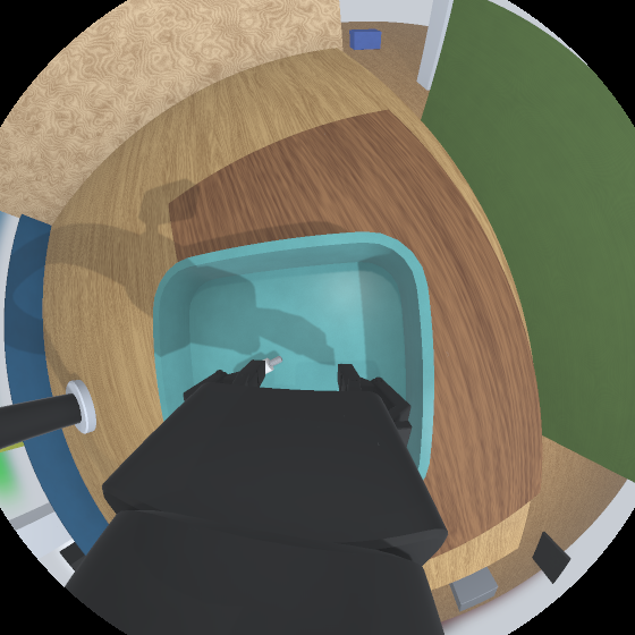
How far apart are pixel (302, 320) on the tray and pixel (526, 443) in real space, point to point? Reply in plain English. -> Somewhere around 287 mm.
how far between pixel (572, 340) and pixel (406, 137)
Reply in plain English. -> Just about 495 mm.
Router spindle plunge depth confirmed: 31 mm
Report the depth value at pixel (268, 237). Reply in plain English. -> Roughly 198 mm from the viewpoint.
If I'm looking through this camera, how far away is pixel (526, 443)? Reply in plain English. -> Roughly 154 mm.
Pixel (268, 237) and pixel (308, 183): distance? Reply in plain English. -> Just about 68 mm.
